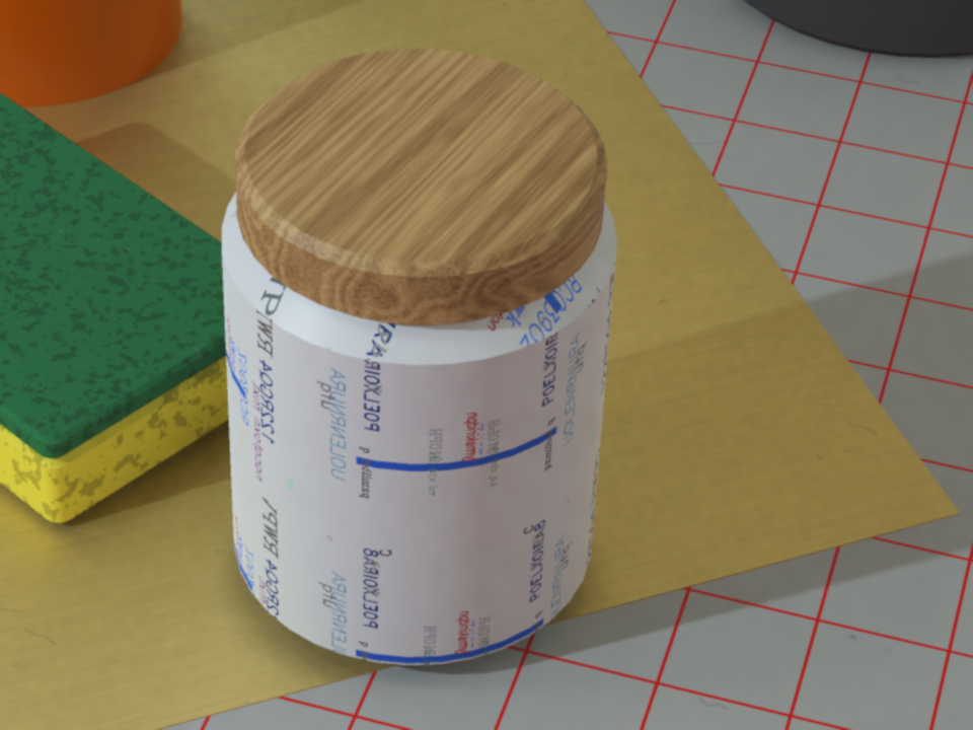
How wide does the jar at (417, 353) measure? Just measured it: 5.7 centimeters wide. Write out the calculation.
True size = 5.7 cm, as given
There's nothing to calculate: the width is 5.7 cm.
